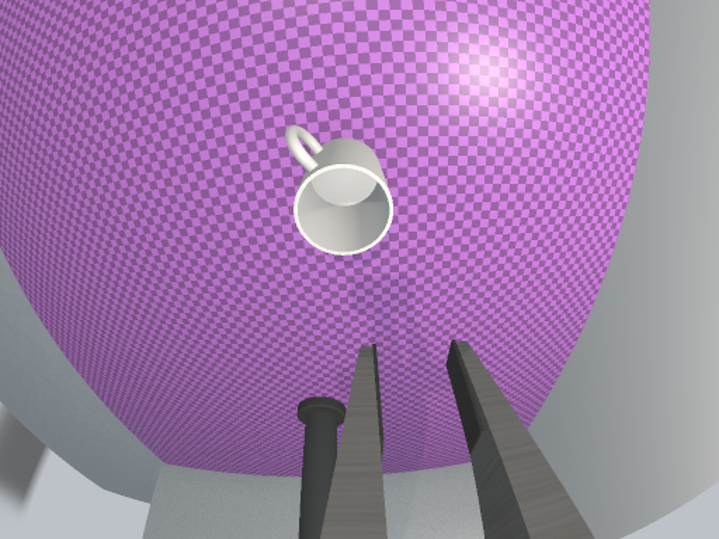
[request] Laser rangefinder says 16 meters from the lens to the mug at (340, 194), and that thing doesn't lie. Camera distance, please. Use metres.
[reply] Roughly 0.342 meters. The 16 meters figure must have the wrong number or unit.
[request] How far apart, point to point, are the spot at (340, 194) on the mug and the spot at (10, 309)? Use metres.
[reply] roughly 2.341 meters
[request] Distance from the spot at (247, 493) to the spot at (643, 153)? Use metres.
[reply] roughly 1.187 meters
